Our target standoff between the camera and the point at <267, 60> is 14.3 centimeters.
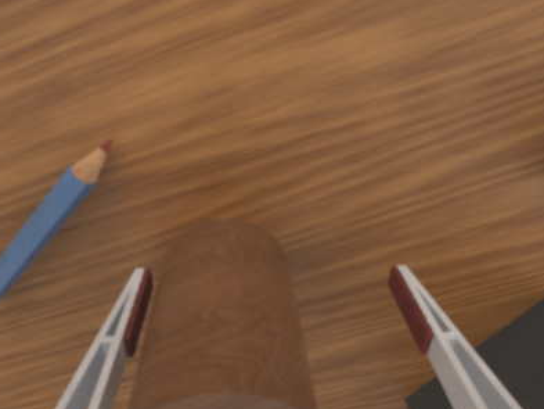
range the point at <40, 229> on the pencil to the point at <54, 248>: 1.8 centimeters
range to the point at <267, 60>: 10.9 centimeters
